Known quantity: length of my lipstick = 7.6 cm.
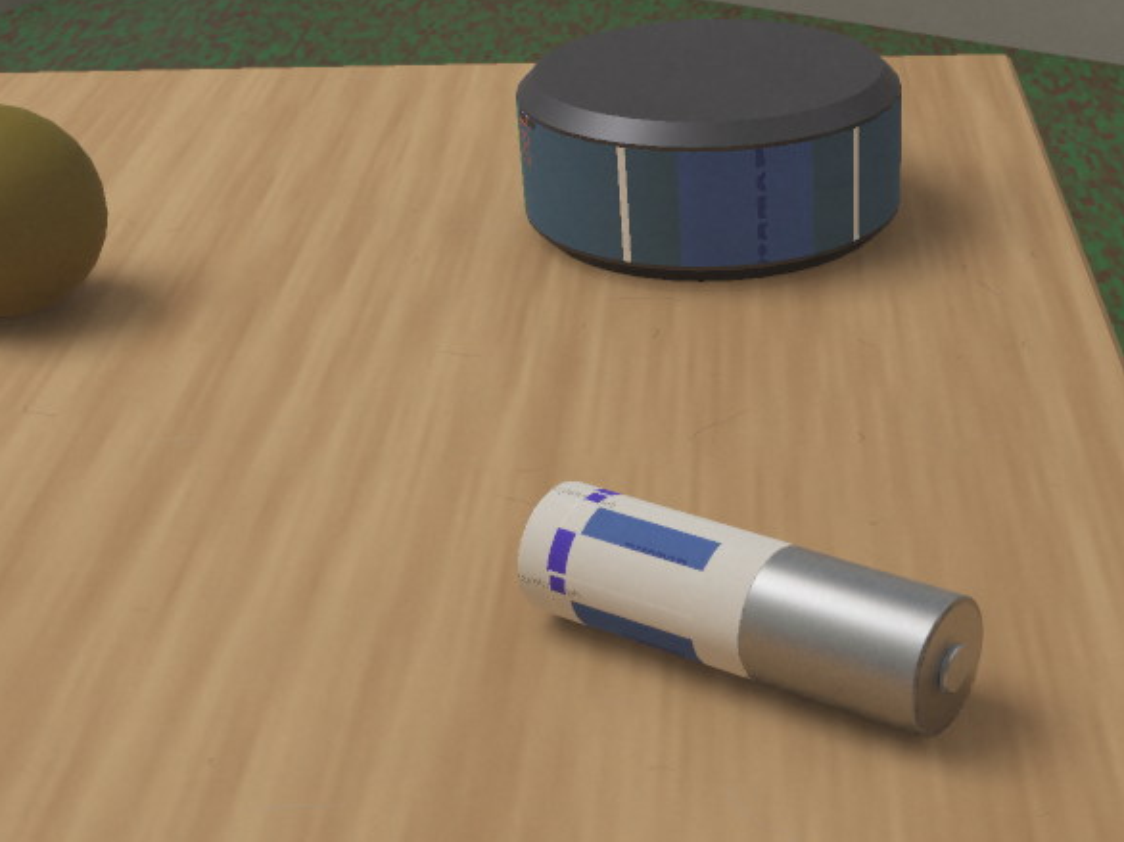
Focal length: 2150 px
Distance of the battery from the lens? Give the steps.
True size ≈ 7.3 cm
Endpoints: (527, 528), (975, 675)
Apparent size = √((975 - 527)² + (675 - 528)²) = 472 px
Depth = focal length · true size / apparent size = 2150 · 7.3 / 472 = 33.3 cm
